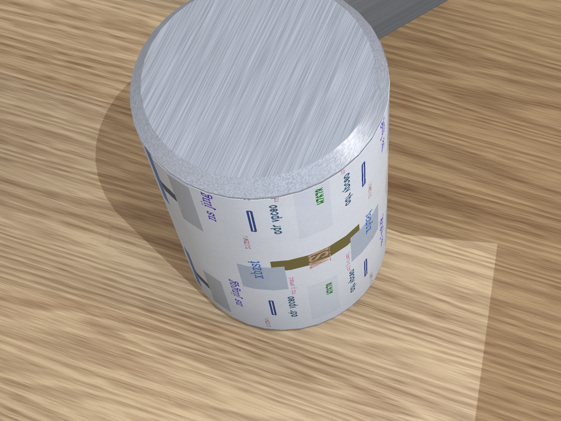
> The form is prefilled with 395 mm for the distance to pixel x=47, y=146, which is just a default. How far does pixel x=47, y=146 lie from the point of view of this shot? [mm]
417 mm, roughly.
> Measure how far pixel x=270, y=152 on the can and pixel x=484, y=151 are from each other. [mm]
About 145 mm, straight-line.
